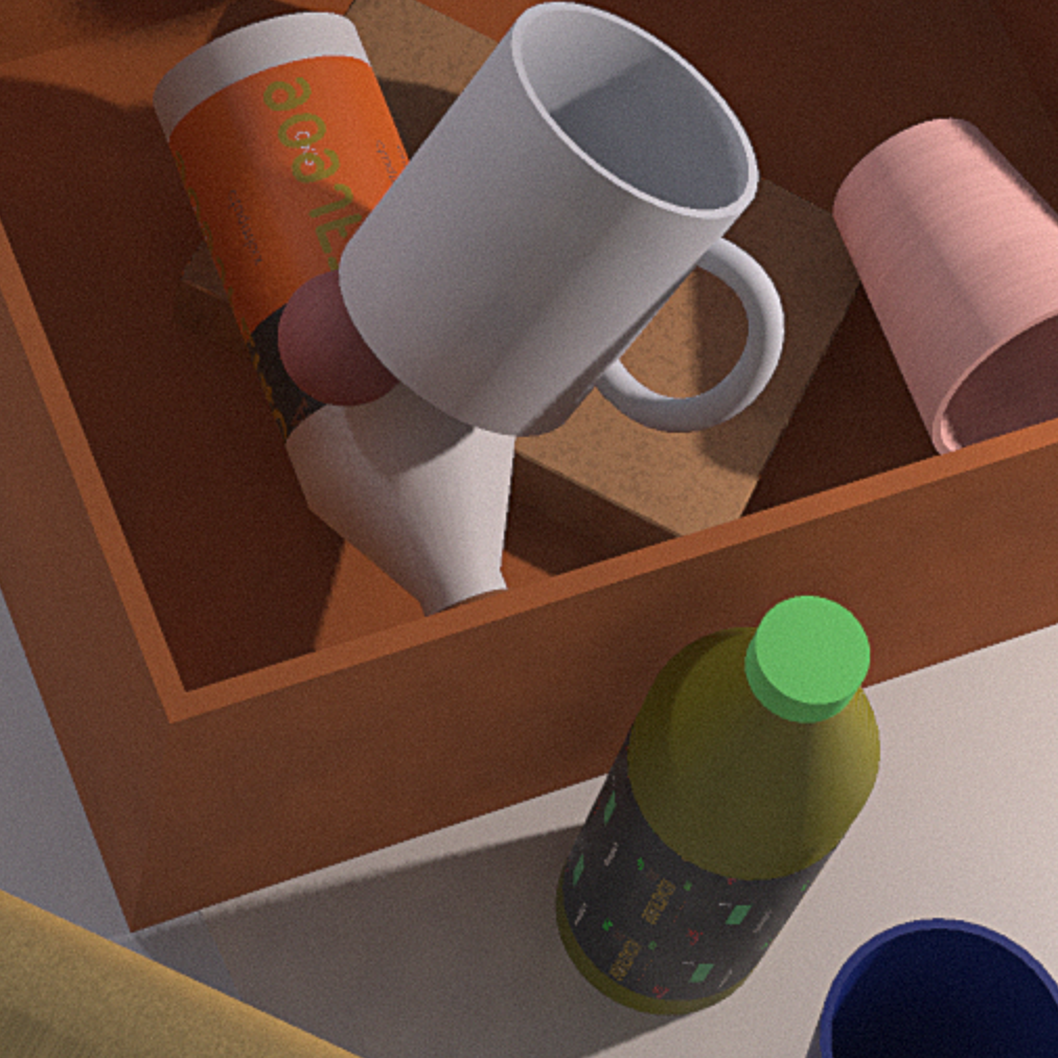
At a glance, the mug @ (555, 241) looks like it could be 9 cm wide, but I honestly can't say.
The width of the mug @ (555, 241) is 12 cm.
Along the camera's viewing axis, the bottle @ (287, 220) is 113 cm out.
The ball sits 108 cm from the camera.
